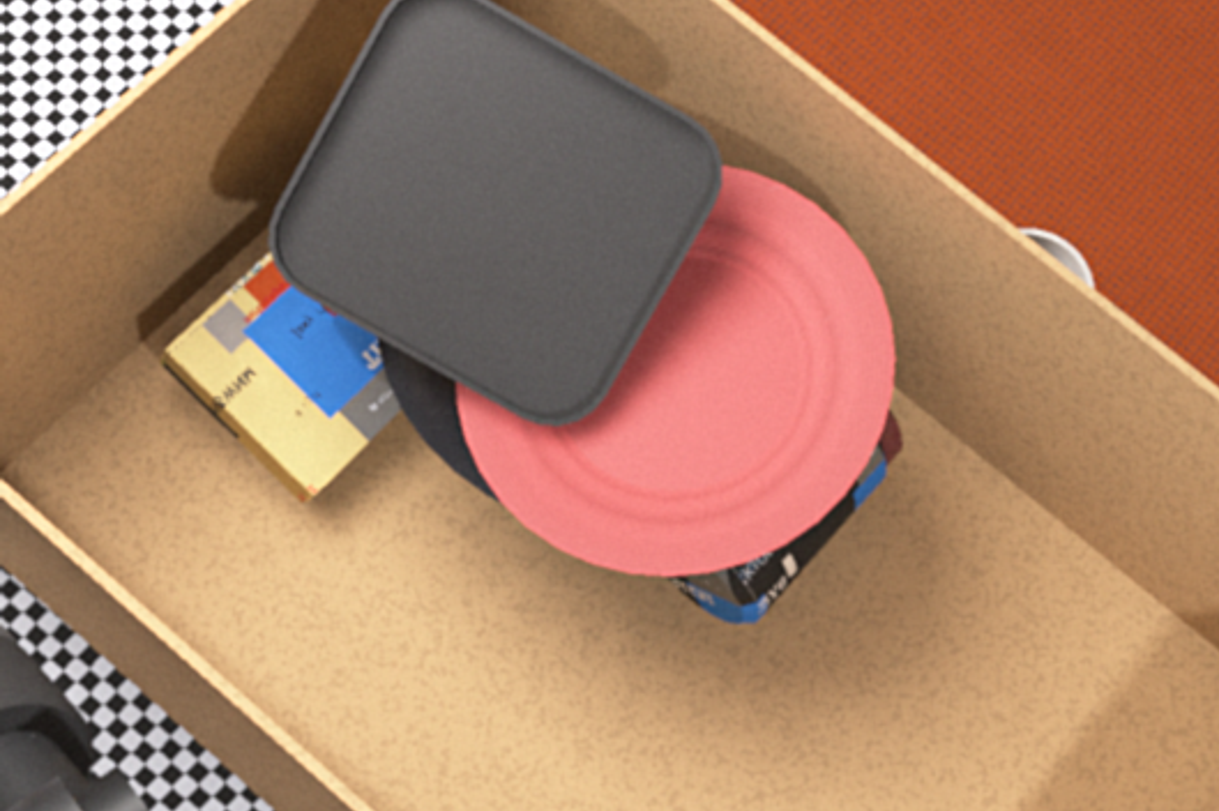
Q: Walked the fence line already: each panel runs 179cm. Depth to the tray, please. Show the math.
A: True size: about 17.9 cm
Opposite edges: (330, 110), (661, 297)
Size in pixels = sqrt((661 - 330)^2 + (297 - 110)^2) = 380 px
Focal length: about 2220 px
Distance from the camera = focal length * true size / size in pixels = 2220 * 17.9 / 380 = 104.6 cm
